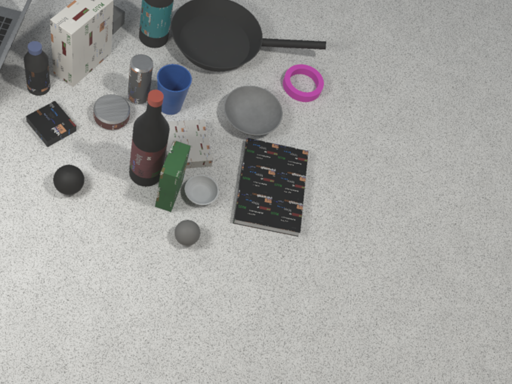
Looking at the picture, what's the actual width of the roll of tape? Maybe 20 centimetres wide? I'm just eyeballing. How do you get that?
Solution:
Depth: about 185.5 cm
Edge pixels: (285, 75), (321, 90)
Apparent span = sqrt((321 - 285)^2 + (90 - 75)^2) = 39 px
Focal length: about 720 px
True span = depth * apparent span / focal length = 185.5 * 39 / 720 = 10.0 cm
